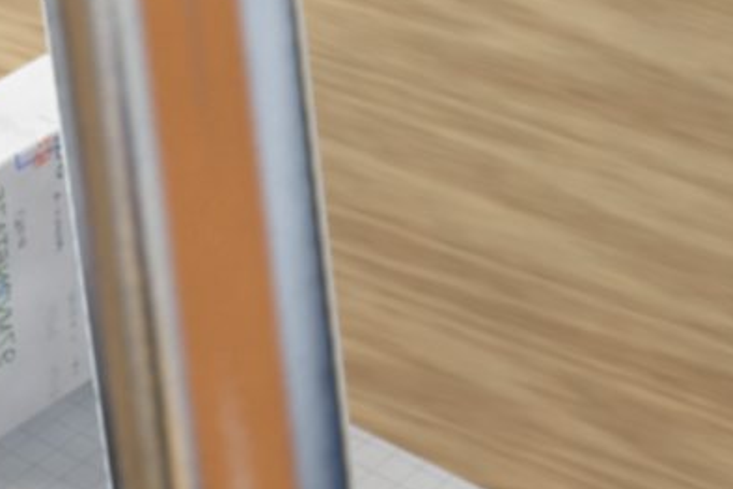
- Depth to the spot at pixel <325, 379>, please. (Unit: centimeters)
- 67.4 centimeters or so.
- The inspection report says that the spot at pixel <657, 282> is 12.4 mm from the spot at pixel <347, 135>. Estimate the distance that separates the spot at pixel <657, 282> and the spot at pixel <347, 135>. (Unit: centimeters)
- I think there's been a mix-up: it looks like 12.4 centimeters, not 12.4 mm.
